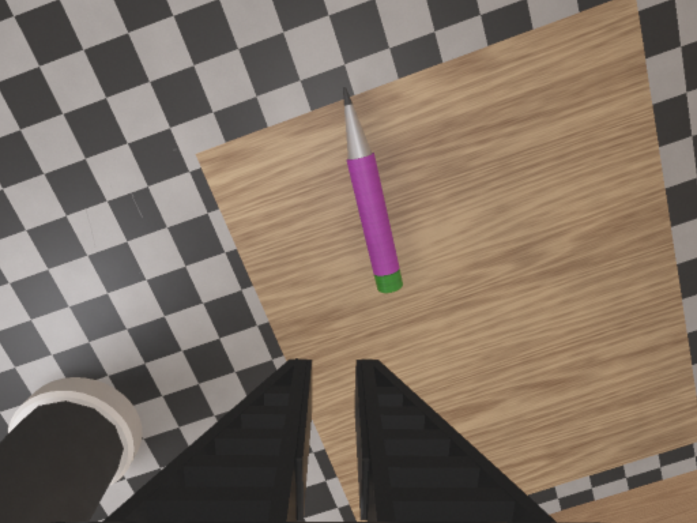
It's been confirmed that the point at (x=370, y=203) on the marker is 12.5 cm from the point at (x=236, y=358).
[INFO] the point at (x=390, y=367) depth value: 29.5 cm
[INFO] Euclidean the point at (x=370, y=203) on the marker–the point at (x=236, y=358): 12.5 cm
